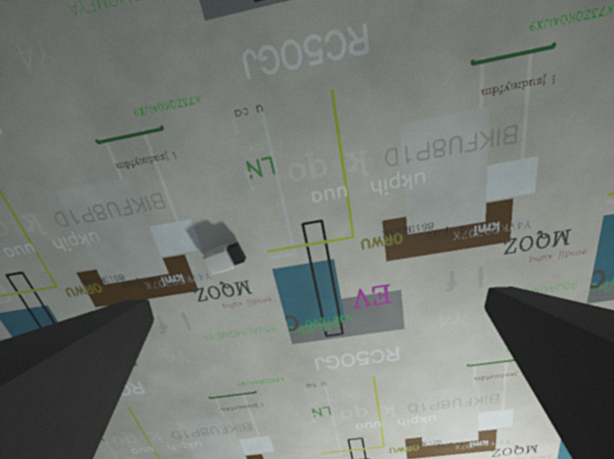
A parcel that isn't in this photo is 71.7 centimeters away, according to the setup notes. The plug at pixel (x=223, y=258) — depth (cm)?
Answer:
20 cm
